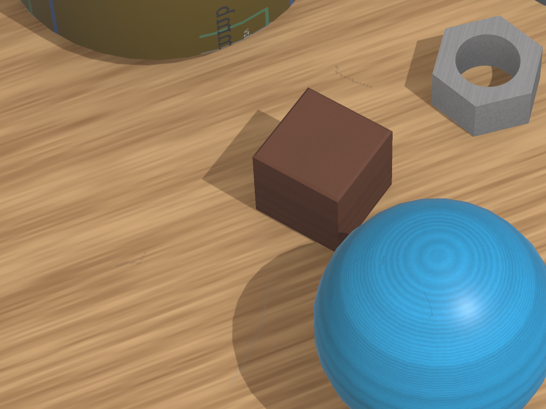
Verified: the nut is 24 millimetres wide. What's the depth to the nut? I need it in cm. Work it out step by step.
True size ≈ 2.4 cm (as stated)
Edge pixels: (435, 63), (537, 88)
Size in pixels = sqrt((537 - 435)^2 + (88 - 63)^2) = 105 px
Focal length ≈ 2520 px
Depth = focal length * true size / size in pixels = 2520 * 2.4 / 105 = 57.6 cm
